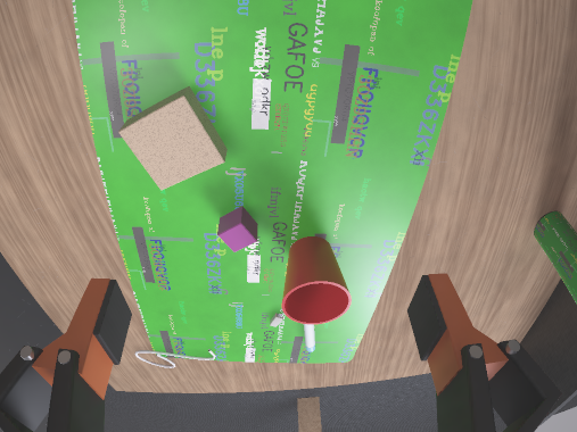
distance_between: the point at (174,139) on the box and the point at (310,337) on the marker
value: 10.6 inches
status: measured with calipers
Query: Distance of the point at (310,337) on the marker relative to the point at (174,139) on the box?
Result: Straight line: 10.6 inches.
